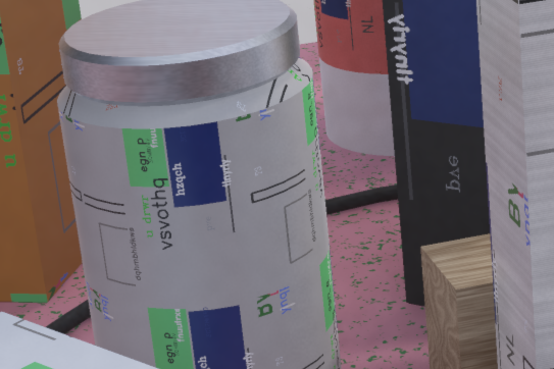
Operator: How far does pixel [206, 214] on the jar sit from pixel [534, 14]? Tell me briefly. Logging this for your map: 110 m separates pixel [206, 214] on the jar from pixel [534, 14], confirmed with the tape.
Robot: 110 m can't be right. It looks like about 112 mm.
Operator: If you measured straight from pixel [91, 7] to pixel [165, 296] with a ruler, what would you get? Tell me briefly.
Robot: roughly 2881 mm
